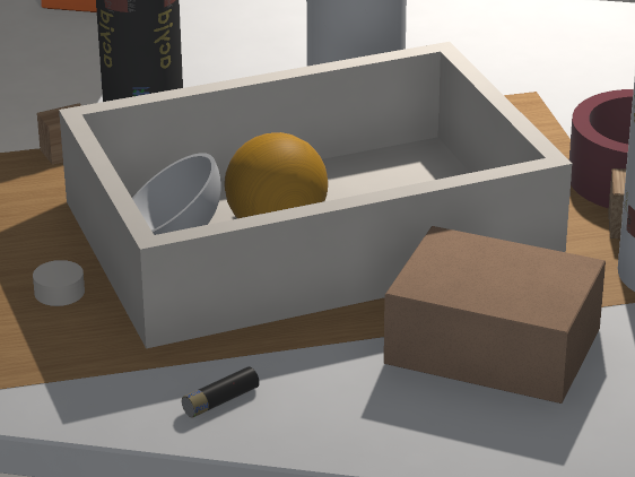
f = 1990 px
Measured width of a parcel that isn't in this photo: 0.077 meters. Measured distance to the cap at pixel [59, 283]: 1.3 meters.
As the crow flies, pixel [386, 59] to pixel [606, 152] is 0.2 meters.
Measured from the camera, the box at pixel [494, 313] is 1.2 meters away.
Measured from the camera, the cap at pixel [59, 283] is 1.3 meters away.
